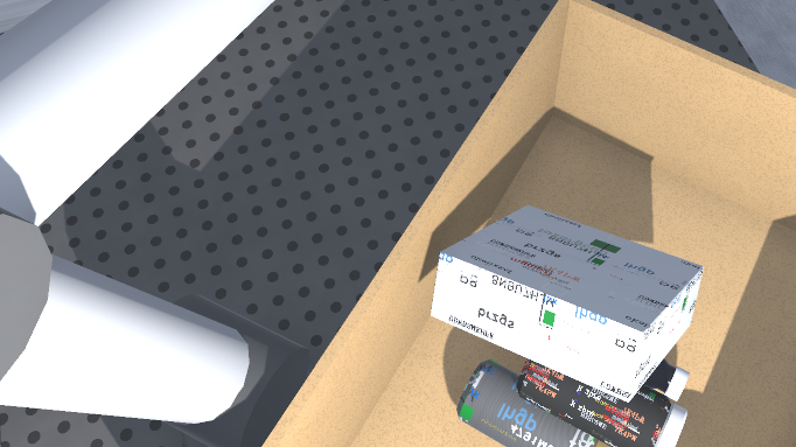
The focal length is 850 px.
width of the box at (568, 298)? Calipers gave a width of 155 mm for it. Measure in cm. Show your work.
True size ≈ 15.5 cm (from the question)
Answer: 15.5 cm
